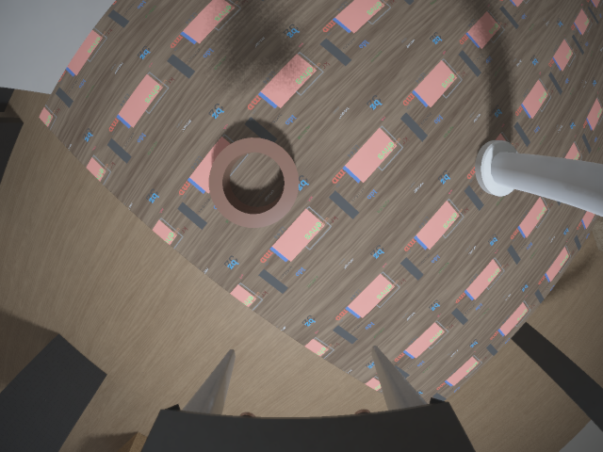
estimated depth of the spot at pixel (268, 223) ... 371 millimetres
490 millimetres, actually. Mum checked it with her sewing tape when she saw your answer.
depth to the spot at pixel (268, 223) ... 490 millimetres
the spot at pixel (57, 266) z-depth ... 1415 millimetres
